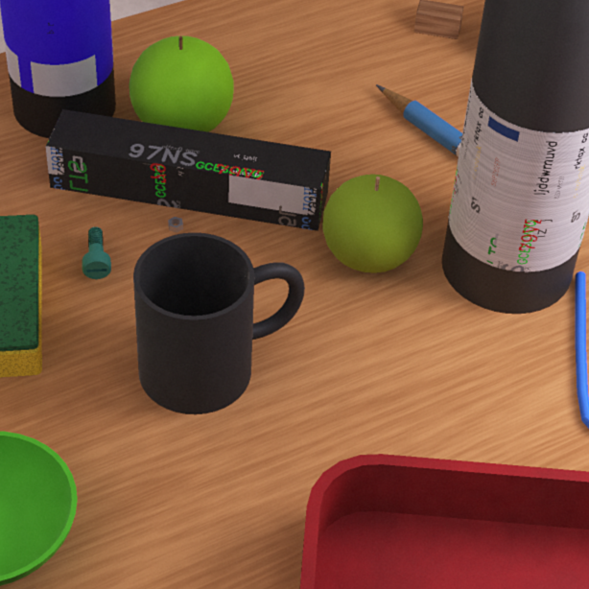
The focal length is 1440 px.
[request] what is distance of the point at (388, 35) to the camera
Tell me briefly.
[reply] Close to 45.1 in.
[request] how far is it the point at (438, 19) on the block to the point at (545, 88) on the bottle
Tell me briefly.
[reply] Roughly 13.5 in in a straight line.
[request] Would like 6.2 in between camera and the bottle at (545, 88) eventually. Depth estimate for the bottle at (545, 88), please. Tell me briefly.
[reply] 31.8 in, roughly.
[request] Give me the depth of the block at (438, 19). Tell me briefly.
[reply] About 44.7 in.
